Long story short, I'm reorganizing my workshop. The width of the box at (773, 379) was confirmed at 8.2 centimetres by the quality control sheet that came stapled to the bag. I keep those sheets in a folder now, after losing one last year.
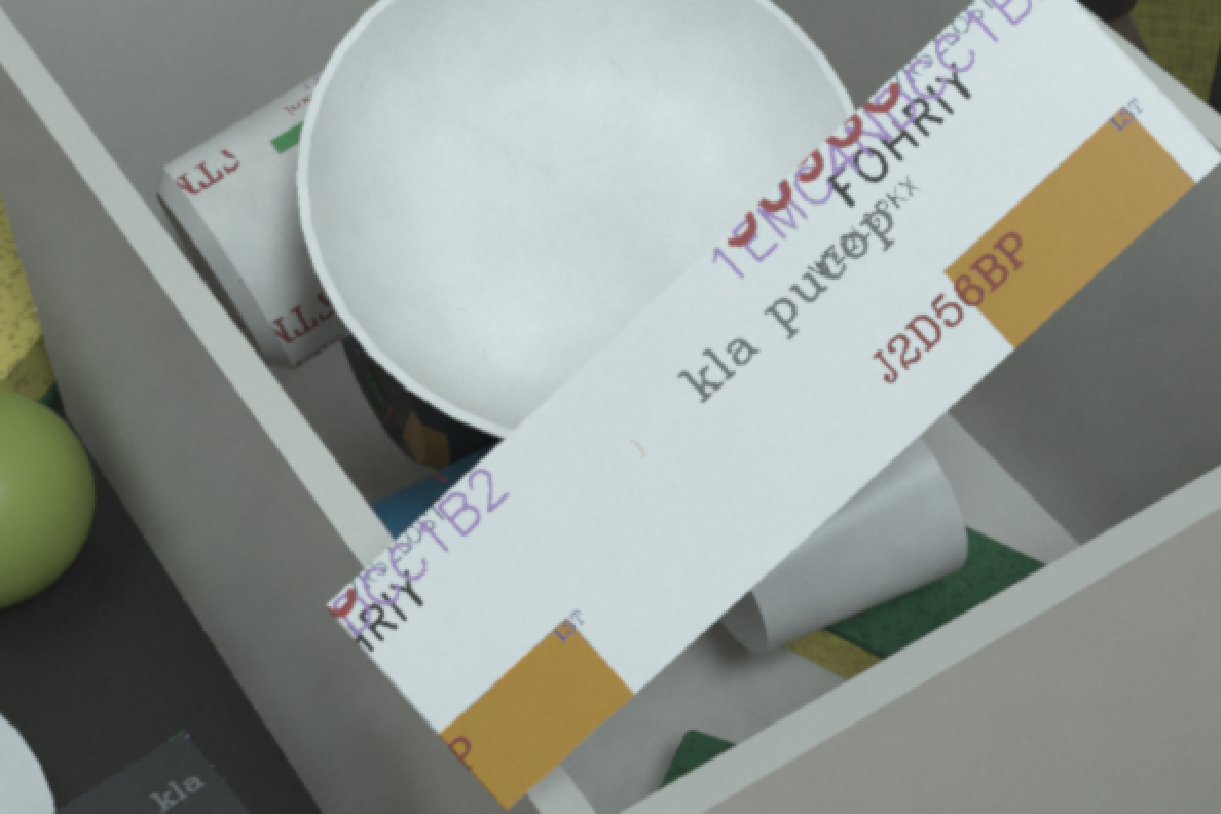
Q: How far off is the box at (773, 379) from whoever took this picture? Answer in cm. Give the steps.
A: True span = 8.2 cm (given)
Edges: (676, 279), (864, 484)
Span in the image = √((864 - 676)² + (484 - 279)²) = 278 px
Focal length ≈ 2280 px
Depth = focal length × true span / span in the image = 2280 × 8.2 / 278 = 67.3 cm
